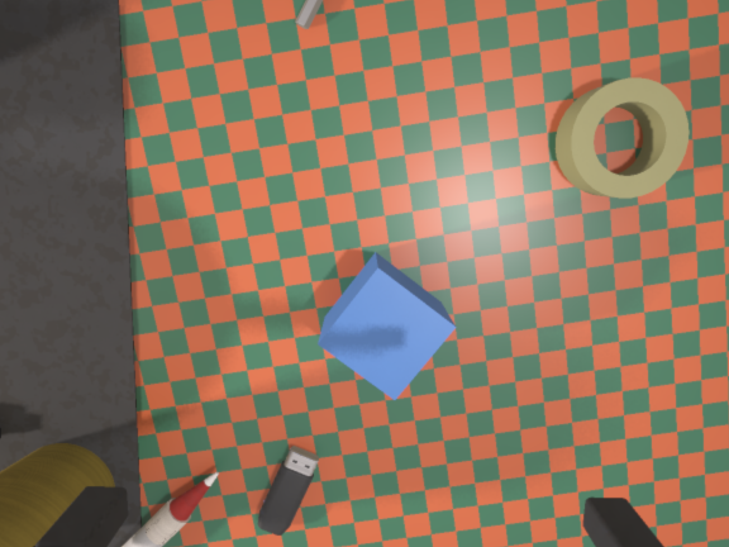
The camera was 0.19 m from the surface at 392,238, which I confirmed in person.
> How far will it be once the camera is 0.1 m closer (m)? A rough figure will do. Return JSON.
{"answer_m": 0.09}
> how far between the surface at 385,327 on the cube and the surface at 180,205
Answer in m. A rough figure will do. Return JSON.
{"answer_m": 0.09}
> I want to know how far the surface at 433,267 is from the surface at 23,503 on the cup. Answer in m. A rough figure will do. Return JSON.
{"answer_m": 0.16}
